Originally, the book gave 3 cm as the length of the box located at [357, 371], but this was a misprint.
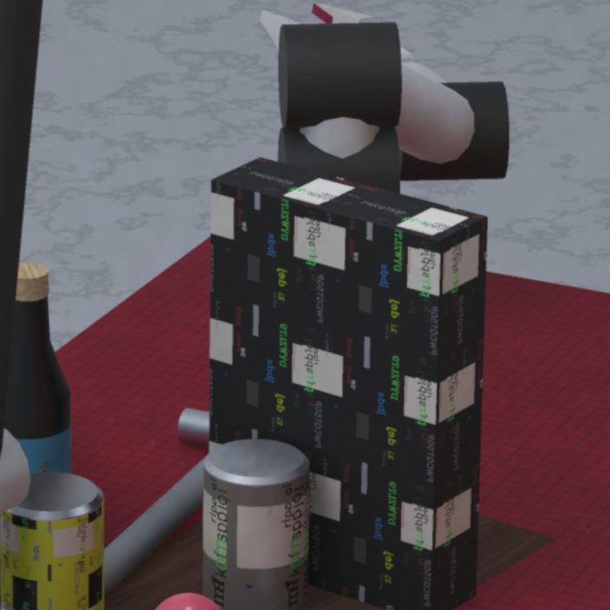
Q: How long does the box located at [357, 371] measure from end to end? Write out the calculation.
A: Depth ≈ 323.0 cm
Endpoints: (337, 592), (350, 180)
Span in the image = √((350 - 337)² + (592 - 180)²) = 412 px
Focal length ≈ 4600 px
True span = depth × span in the image / focal length = 323.0 × 412 / 4600 = 28.9 cm
